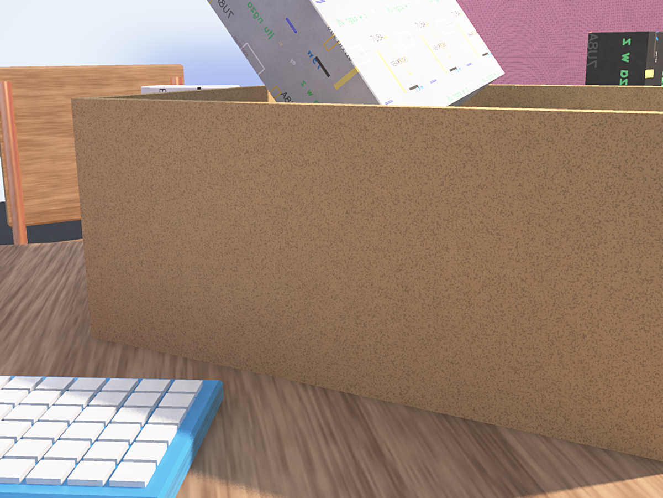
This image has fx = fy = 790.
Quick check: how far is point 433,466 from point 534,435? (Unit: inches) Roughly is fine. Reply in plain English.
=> My estimate is 3 inches.
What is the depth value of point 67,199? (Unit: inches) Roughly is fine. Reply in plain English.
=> About 70 inches from the camera.
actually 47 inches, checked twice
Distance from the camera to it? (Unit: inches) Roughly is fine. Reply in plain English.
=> No need to estimate: it's 47 inches.
